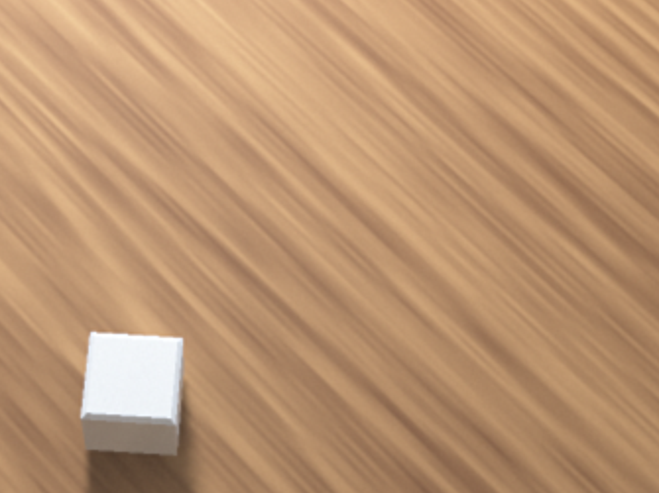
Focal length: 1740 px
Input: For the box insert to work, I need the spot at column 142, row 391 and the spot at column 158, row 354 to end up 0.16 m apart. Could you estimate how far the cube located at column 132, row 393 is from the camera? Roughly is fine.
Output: 0.44 m
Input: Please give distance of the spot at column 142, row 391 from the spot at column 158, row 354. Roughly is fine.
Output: 0.01 m
